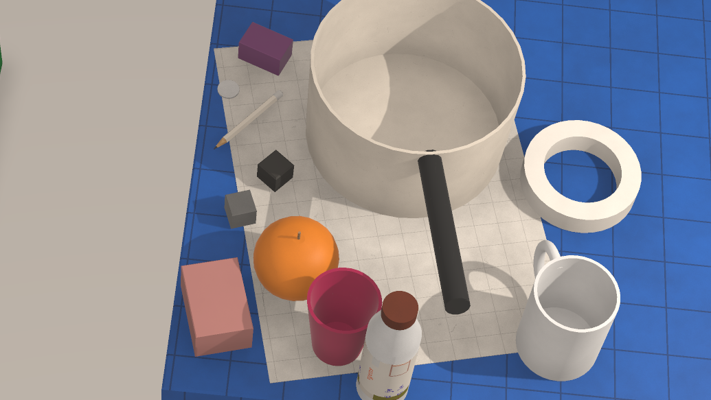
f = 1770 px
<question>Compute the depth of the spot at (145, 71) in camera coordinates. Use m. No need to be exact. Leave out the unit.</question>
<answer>2.6</answer>
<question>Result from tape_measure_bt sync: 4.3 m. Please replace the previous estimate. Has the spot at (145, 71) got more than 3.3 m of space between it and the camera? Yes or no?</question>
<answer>Yes</answer>
